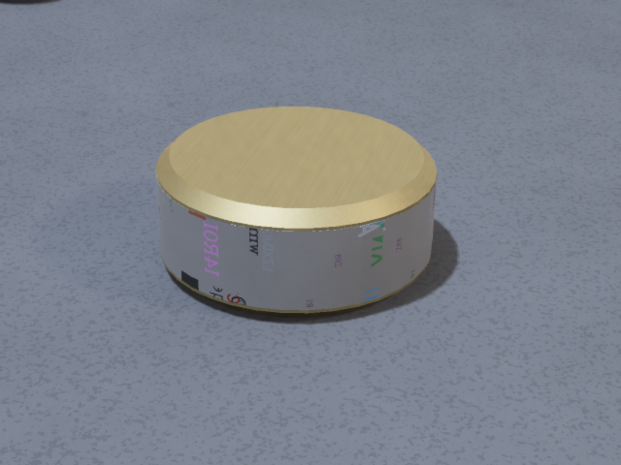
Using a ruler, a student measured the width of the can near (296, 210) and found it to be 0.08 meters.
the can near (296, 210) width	0.08 meters.
